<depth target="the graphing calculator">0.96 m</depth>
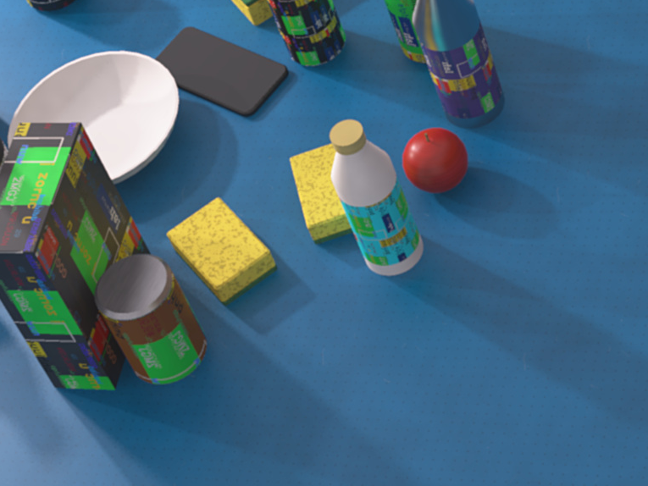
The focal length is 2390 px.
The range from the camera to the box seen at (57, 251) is 2.1 m.
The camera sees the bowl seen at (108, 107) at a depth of 2.44 m.
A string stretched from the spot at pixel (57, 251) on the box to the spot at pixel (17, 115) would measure 0.36 m.
